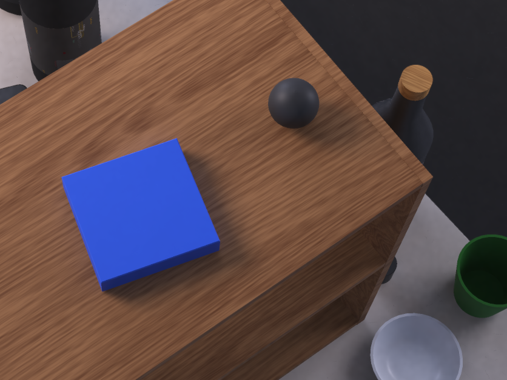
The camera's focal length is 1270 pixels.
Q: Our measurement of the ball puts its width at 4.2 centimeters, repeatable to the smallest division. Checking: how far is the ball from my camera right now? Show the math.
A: Physical size = 4.2 cm, as given
Edge pixels: (275, 120), (311, 85)
Size in the image = sqrt((311 - 275)^2 + (120 - 85)^2) = 50 px
Distance from the camera = focal length * physical size / size in the image = 1270 * 4.2 / 50 = 106.7 cm
